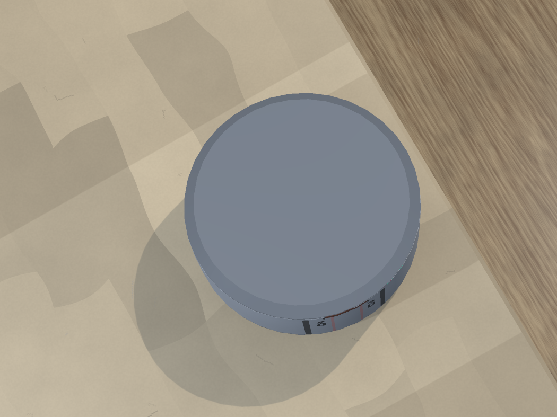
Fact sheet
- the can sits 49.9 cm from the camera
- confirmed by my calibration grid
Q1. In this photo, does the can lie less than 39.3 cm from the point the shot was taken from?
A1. no

